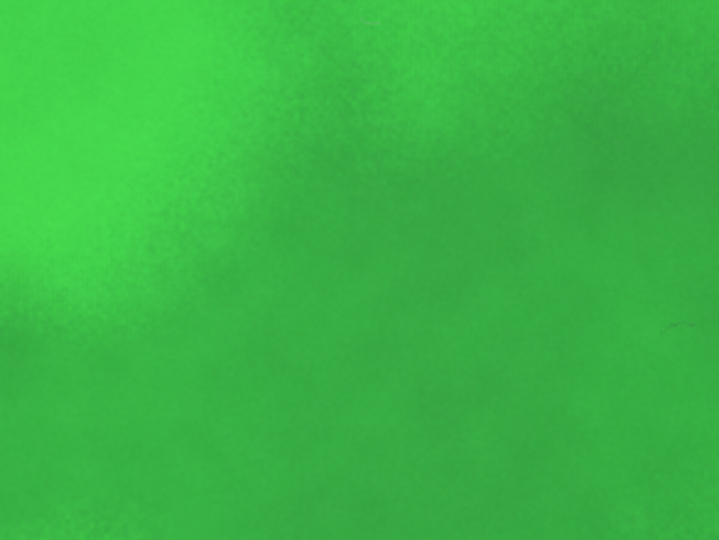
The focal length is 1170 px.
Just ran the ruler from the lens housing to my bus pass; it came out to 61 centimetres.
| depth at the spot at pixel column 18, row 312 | 18 centimetres |
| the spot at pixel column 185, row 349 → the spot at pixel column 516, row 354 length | 5.5 centimetres |
